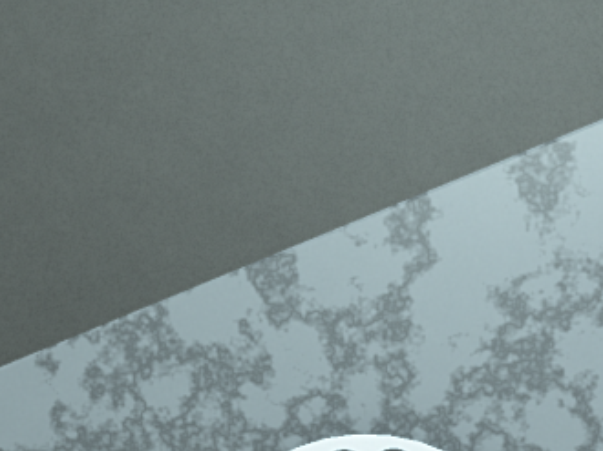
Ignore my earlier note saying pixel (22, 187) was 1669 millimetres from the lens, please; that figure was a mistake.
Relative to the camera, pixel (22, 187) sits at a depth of 1314 millimetres.
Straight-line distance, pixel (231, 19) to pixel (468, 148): 502 millimetres.
